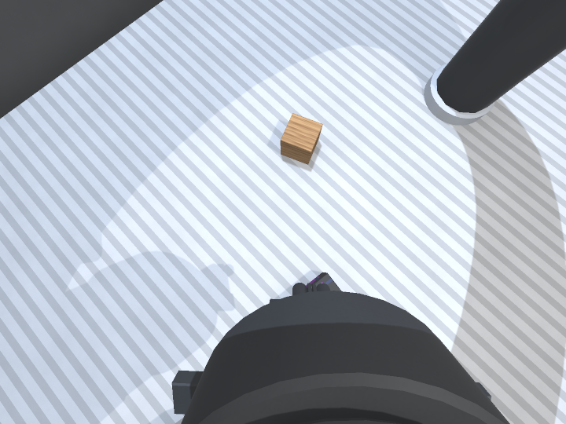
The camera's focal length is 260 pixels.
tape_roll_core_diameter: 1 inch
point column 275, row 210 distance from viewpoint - 13.1 inches
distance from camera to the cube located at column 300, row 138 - 12.2 inches
